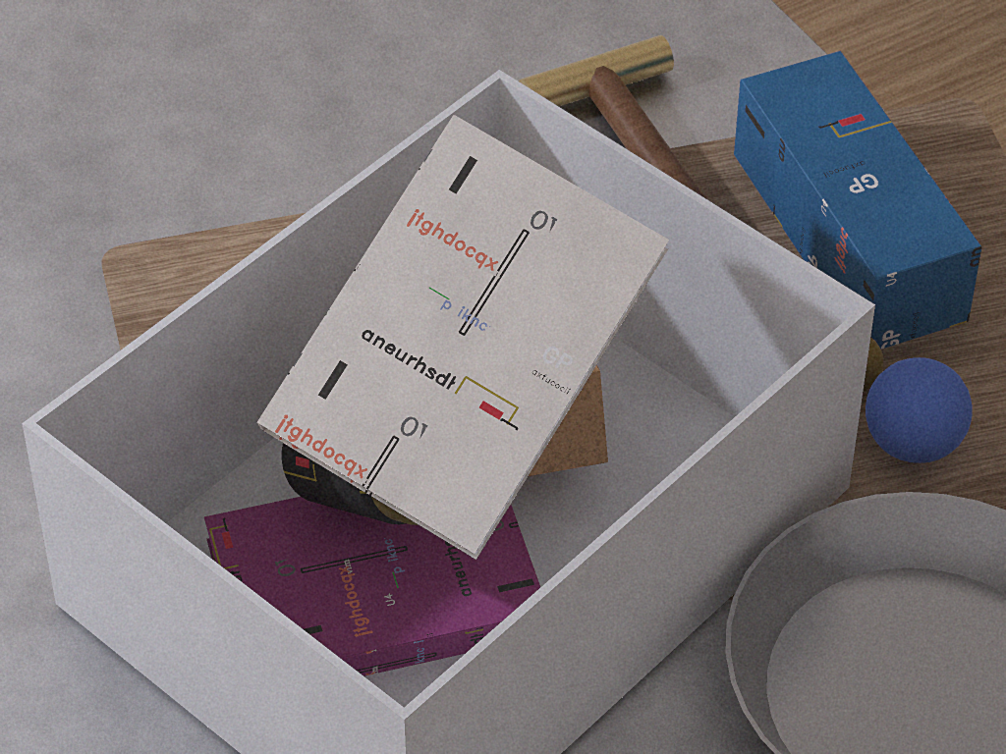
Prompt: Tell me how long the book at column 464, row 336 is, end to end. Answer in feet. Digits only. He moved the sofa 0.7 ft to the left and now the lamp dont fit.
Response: 0.7

